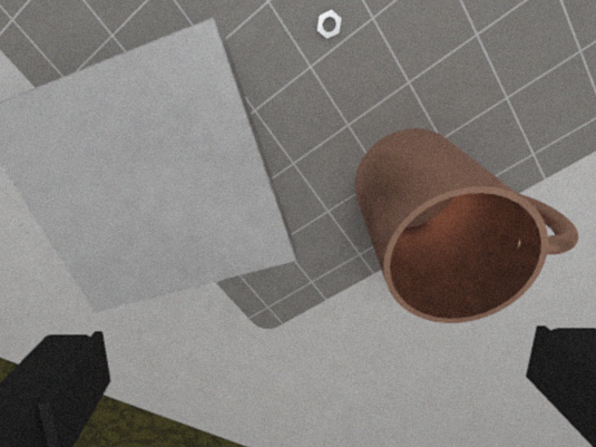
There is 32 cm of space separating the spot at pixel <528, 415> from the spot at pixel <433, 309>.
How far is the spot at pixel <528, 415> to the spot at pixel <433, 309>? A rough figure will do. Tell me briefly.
It's 32 cm, as stated.
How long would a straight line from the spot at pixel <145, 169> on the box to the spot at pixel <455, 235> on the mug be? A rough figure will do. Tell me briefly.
It comes to 25 cm.
